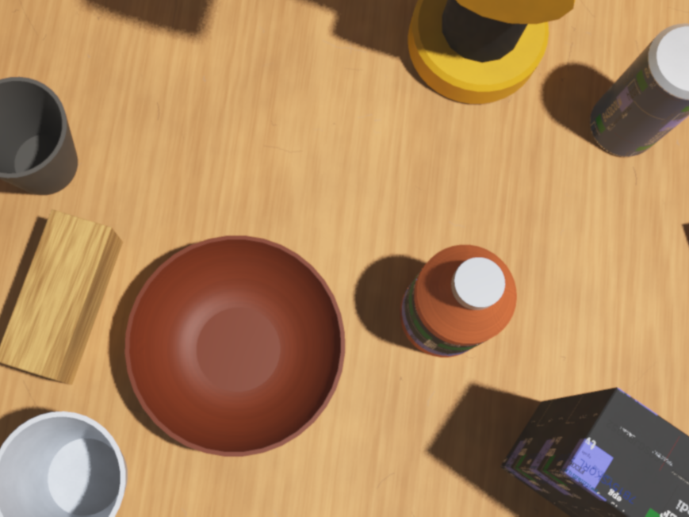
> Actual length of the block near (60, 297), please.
111 millimetres
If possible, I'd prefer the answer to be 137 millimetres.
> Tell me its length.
111 millimetres
